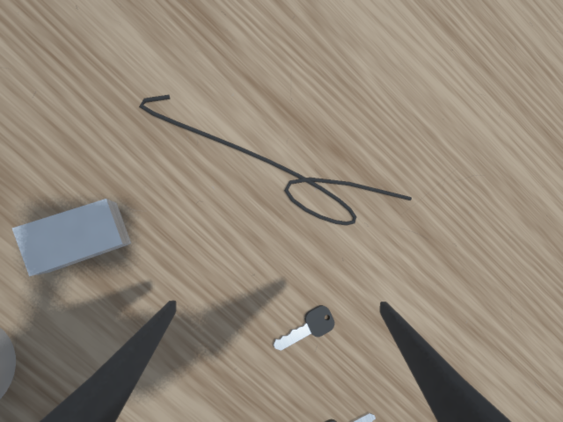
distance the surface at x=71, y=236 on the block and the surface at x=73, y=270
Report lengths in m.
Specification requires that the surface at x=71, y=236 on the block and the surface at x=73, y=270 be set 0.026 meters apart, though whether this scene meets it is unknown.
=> Approximately 0.031 meters.
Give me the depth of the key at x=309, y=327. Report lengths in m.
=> Approximately 0.232 meters.
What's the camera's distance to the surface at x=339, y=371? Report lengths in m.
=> It's about 0.238 meters away.
